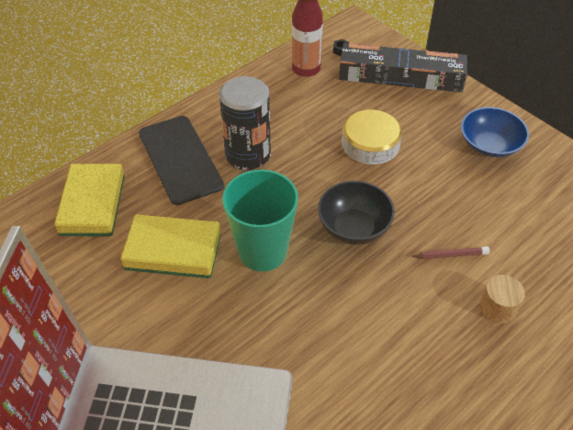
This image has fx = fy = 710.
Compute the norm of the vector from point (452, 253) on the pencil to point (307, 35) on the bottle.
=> 16 in
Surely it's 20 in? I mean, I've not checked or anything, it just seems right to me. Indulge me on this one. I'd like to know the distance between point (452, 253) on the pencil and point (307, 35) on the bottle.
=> 16 in
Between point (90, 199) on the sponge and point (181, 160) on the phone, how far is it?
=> 6 in
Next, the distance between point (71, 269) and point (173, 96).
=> 64 in
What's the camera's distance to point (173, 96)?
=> 96 in
